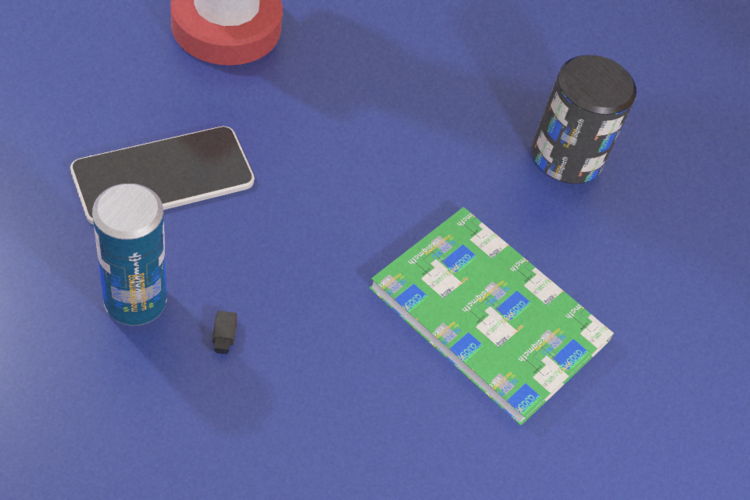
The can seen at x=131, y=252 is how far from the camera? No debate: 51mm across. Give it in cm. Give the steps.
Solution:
True size = 5.1 cm (from the question)
Edges: (98, 257), (164, 252)
Size in pixels = sqrt((164 - 98)^2 + (257 - 252)^2) = 66 px
Focal length: about 1120 px
Depth = focal length * true size / size in pixels = 1120 * 5.1 / 66 = 86.5 cm
